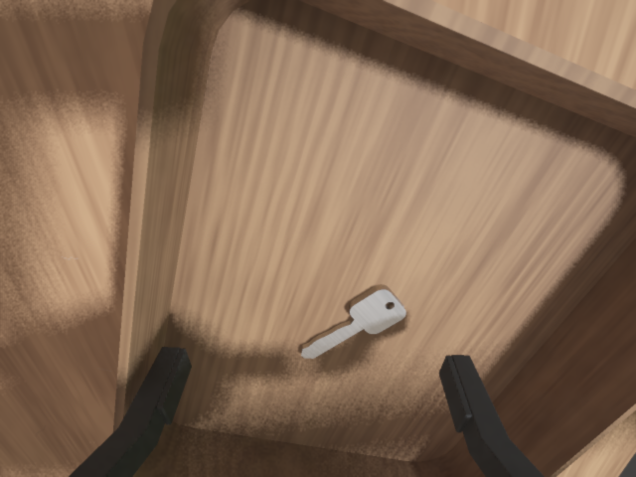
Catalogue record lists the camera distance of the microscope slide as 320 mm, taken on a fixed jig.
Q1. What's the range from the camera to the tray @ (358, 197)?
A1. About 116 mm.

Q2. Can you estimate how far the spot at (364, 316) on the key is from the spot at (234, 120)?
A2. About 89 mm.

